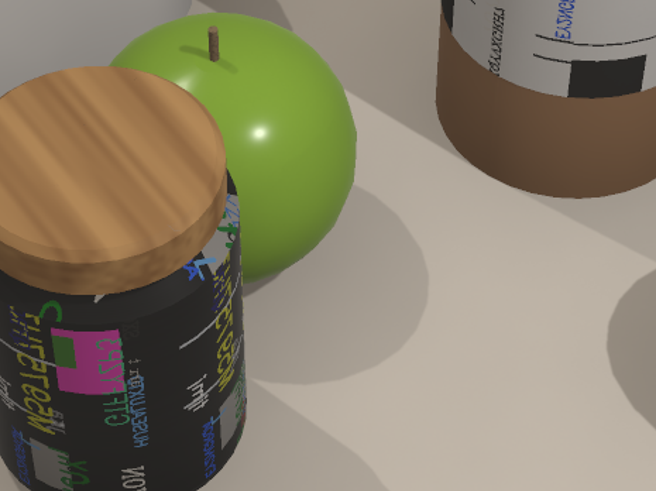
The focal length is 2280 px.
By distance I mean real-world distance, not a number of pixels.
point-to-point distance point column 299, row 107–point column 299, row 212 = 0.027m
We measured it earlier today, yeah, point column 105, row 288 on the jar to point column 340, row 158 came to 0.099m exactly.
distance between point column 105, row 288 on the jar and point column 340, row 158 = 0.099m
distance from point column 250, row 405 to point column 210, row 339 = 0.06m
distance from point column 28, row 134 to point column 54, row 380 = 0.052m
